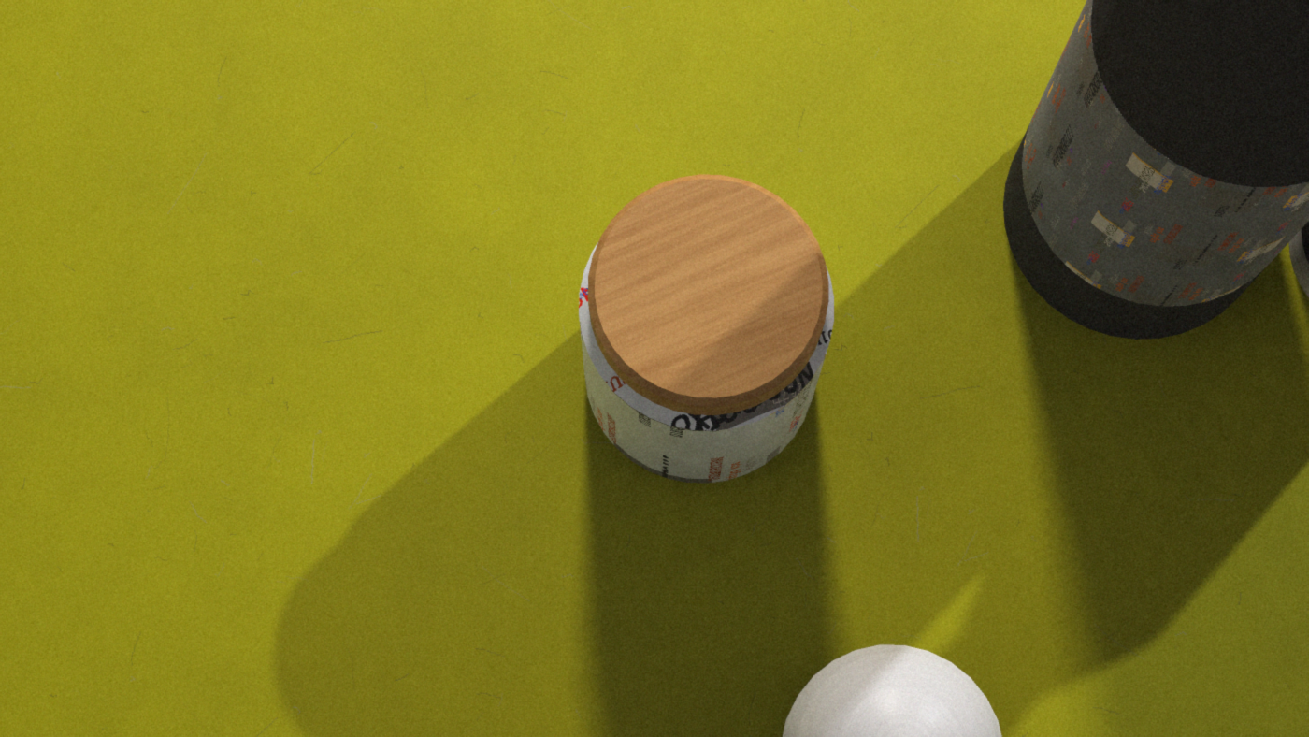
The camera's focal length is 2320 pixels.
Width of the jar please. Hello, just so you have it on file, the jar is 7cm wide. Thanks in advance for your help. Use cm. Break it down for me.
True size = 7.0 cm (given)
Answer: 7.0 cm
